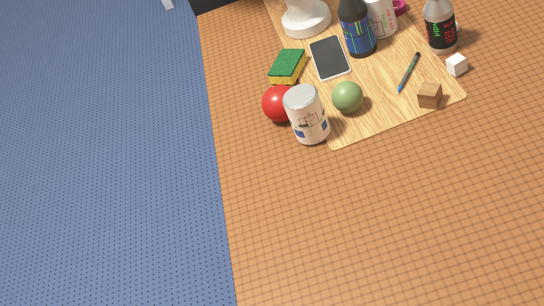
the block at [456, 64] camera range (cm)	135
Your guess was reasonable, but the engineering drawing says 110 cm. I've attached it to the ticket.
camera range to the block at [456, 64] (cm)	110
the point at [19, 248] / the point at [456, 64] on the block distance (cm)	170
